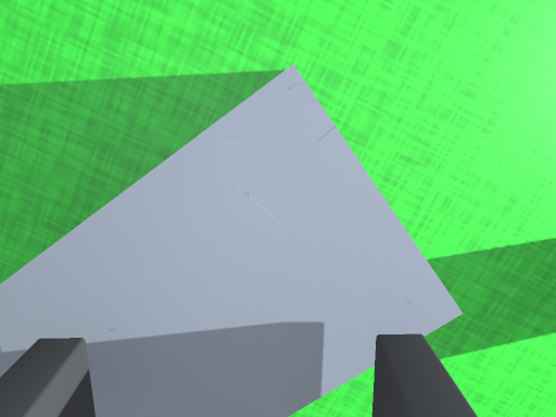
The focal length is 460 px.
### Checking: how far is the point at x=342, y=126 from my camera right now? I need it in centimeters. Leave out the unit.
16.3

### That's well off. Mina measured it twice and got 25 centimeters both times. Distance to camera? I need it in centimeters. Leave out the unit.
25

